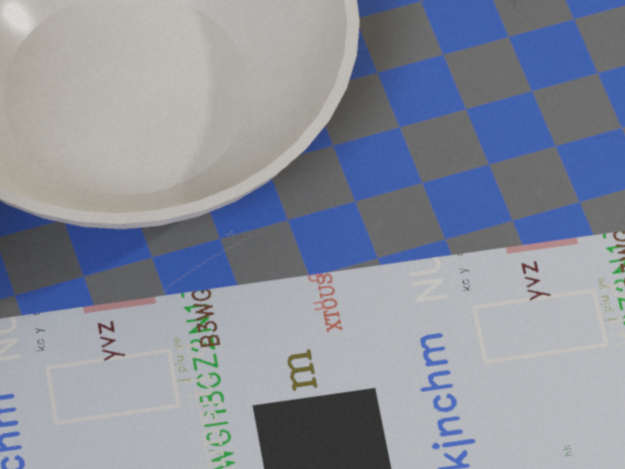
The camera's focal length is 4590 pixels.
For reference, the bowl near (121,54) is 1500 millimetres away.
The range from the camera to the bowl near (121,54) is 1500 millimetres.
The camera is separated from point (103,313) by 1452 millimetres.
